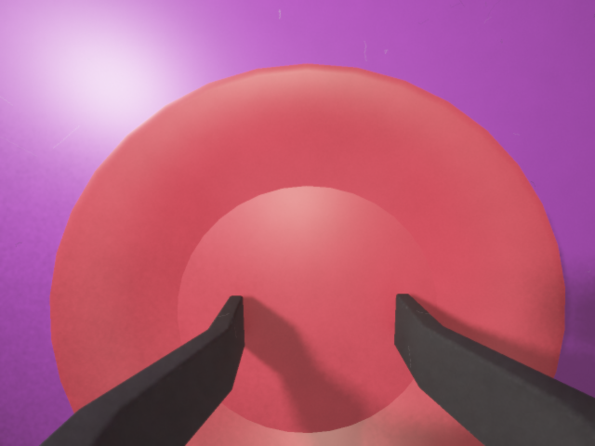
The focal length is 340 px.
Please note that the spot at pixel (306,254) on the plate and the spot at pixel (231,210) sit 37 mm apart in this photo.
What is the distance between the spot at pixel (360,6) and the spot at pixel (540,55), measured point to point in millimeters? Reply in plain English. A string stretched from the spot at pixel (360,6) to the spot at pixel (540,55) would measure 77 mm.
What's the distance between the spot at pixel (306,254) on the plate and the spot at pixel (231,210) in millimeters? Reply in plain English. The distance from the spot at pixel (306,254) on the plate to the spot at pixel (231,210) is 37 mm.
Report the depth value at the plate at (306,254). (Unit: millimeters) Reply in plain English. The z-distance from the camera to the plate at (306,254) is 147 mm.
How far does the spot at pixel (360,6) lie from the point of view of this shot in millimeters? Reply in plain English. Seen from the camera, the spot at pixel (360,6) lies at a depth of 136 mm.
